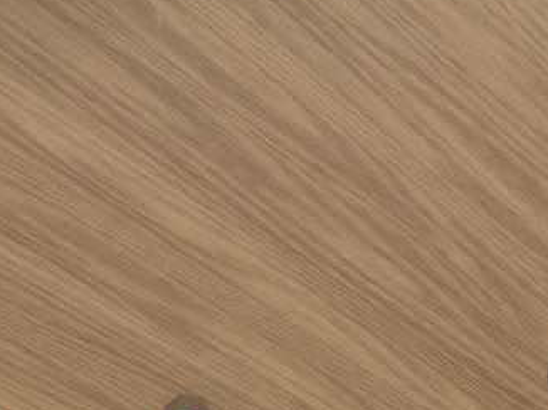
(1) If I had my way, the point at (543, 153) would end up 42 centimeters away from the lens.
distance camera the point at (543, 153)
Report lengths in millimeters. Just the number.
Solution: 485
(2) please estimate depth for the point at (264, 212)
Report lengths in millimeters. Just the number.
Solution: 493
